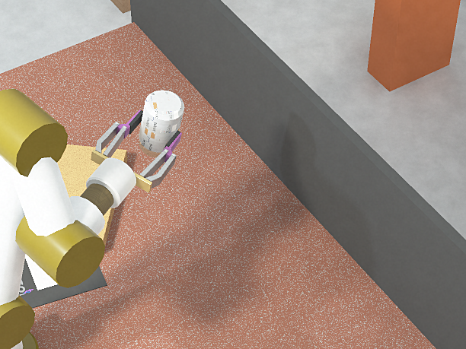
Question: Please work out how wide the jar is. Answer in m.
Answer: approximately 0.06 metres

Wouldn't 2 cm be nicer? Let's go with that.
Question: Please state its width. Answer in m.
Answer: approximately 0.06 metres

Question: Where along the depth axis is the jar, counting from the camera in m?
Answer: approximately 2.01 metres

